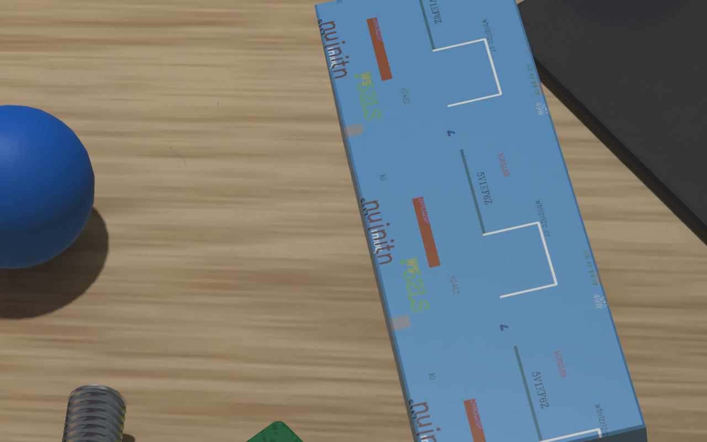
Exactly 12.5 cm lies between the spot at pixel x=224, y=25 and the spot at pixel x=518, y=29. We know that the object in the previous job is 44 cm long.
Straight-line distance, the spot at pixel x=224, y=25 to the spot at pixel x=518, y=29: 12.5 cm.
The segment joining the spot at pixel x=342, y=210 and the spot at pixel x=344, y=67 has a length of 5.8 cm.
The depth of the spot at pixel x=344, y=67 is 73.1 cm.
